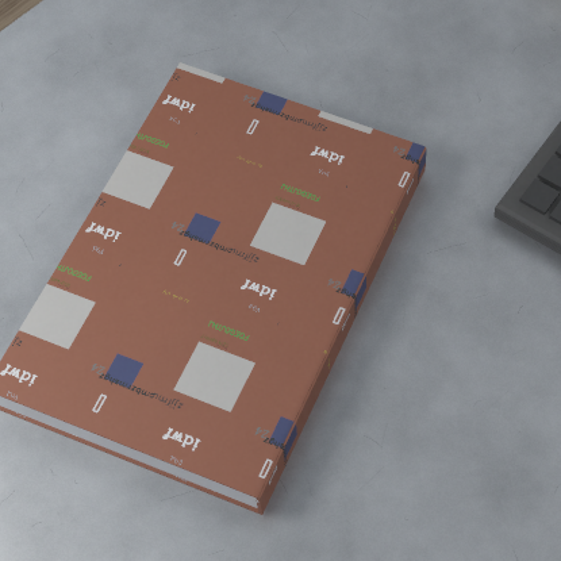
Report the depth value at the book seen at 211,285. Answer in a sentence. The depth is 768 millimetres.
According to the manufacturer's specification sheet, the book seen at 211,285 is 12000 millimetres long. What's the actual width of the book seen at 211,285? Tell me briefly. Approximately 154 millimetres.
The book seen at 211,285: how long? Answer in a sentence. That 12000 millimetres doesn't fit this picture. I'd estimate 221 millimetres.
